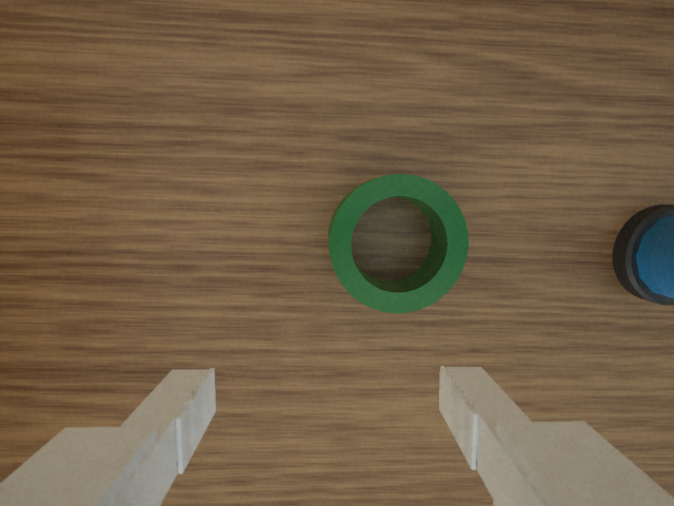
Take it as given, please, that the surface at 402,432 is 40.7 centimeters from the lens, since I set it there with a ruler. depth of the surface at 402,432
Based on your figure, 40.7 centimeters.
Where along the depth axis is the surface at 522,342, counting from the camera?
40.1 centimeters from the camera.
